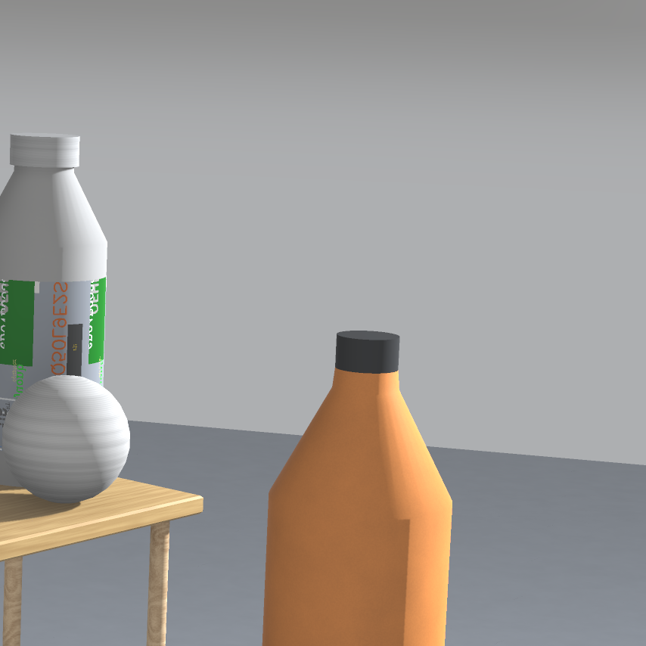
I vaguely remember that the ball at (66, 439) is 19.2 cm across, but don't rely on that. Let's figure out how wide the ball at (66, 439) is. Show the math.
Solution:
Distance ≈ 85.6 cm
Edges: (2, 439), (129, 439)
Size in pixels = 129 - 2 = 127 px
Focal length ≈ 2090 px
Physical size = distance · size in pixels / focal length = 85.6 · 127 / 2090 = 5.2 cm
